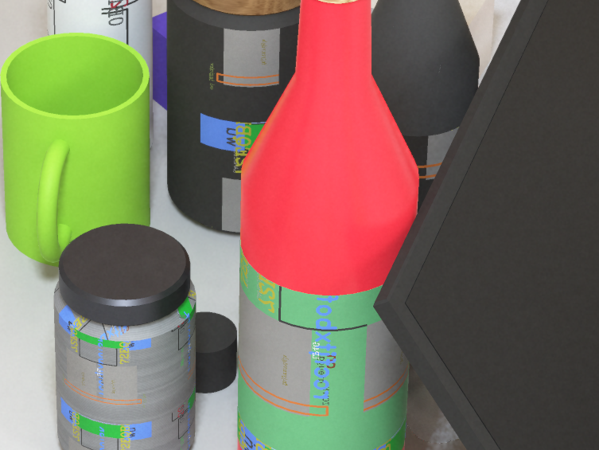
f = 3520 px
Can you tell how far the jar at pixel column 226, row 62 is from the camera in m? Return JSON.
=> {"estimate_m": 1.7}
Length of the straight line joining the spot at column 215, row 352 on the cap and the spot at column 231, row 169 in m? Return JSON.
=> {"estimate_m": 0.12}
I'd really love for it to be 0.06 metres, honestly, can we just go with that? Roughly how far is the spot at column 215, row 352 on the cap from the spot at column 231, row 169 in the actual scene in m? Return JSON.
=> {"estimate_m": 0.12}
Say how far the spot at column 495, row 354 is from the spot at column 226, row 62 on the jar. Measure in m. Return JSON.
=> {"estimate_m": 0.26}
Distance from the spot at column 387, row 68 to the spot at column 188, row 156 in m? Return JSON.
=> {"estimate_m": 0.16}
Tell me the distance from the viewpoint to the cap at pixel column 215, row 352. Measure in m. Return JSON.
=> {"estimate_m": 1.66}
